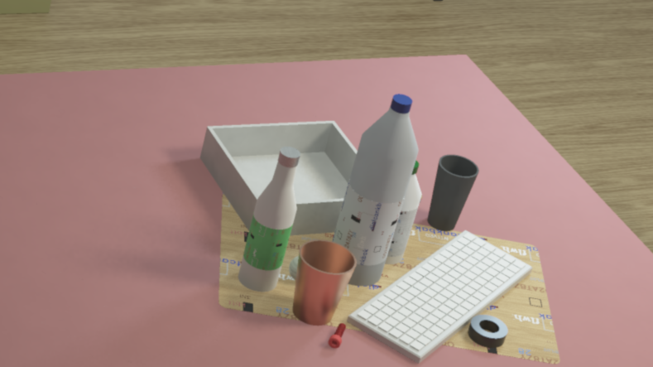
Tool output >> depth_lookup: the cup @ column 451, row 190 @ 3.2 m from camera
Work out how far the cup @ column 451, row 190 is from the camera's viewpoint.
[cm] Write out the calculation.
Distance from the camera ≈ 320.0 cm (from the question)
So the depth is 320.0 cm.
